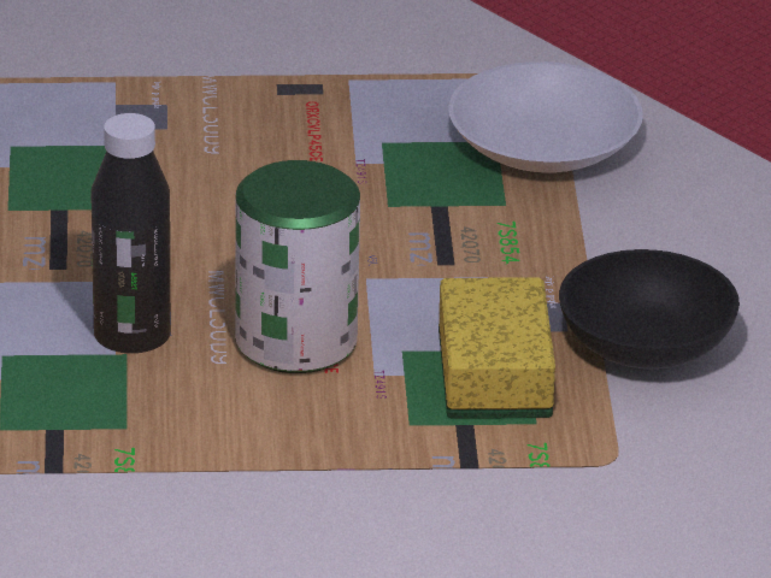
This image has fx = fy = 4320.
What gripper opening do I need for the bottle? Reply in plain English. The true width of the bottle is 5 centimeters.
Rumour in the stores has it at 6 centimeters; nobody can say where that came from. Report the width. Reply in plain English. In reality, the bottle is 5 centimeters wide.
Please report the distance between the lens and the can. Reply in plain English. In camera coordinates, the can has a depth of 255 centimeters.
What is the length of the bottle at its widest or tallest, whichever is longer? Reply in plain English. The longest visible dimension of the bottle is 15 centimeters.
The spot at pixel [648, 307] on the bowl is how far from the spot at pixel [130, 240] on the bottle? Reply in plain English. Between the spot at pixel [130, 240] on the bottle and the spot at pixel [648, 307] on the bowl, the distance is 33 centimeters.
